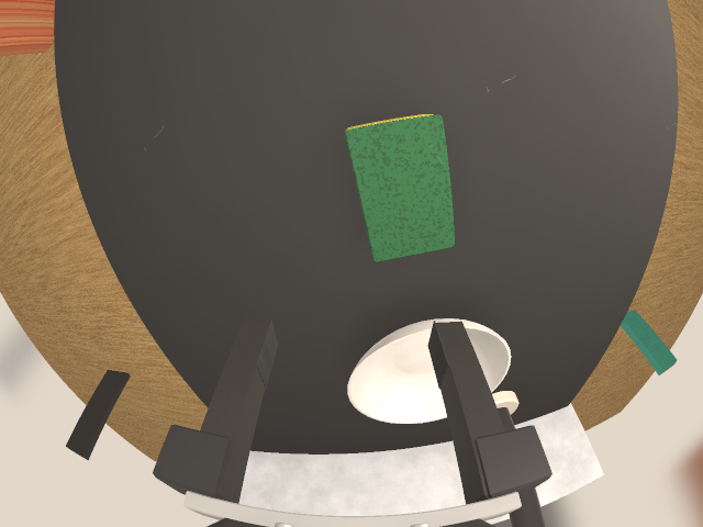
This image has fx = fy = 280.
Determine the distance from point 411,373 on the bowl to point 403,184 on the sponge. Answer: 9.8 inches
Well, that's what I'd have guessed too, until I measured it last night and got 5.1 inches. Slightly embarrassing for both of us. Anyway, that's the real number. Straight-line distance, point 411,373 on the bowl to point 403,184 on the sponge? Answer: 5.1 inches
